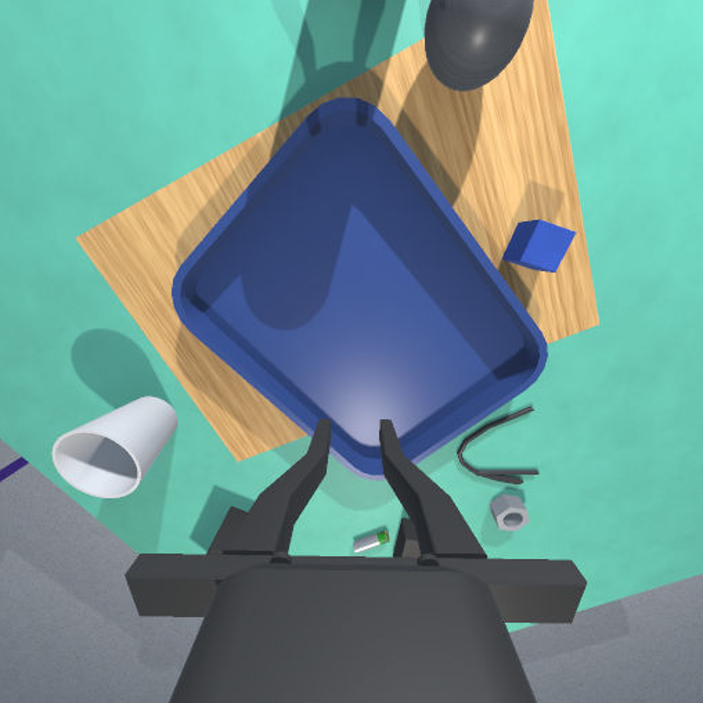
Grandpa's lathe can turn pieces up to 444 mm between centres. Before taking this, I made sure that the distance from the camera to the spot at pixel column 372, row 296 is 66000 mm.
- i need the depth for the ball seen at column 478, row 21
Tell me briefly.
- That's 167 mm.
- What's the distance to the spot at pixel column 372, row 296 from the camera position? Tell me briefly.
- Roughly 284 mm. The 66000 mm figure must have the wrong number or unit.
